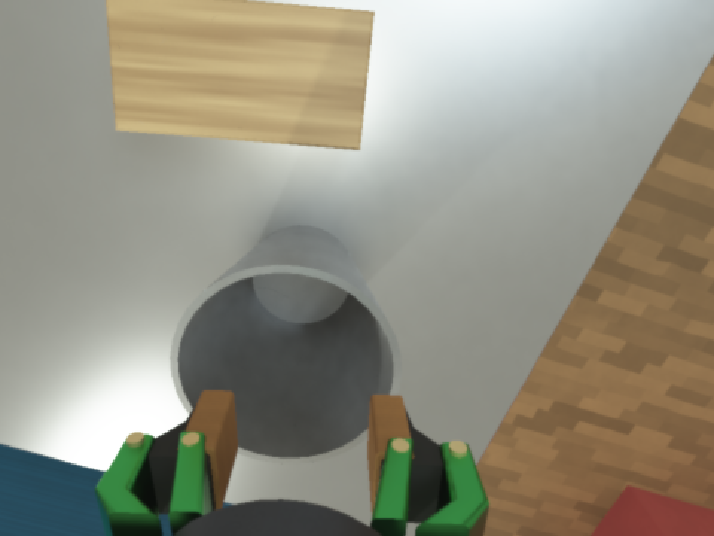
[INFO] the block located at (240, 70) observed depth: 18.1 cm
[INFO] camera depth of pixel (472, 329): 27.8 cm
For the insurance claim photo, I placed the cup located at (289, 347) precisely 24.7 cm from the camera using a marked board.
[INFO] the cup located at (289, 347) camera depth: 24.7 cm
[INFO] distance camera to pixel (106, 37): 21.3 cm
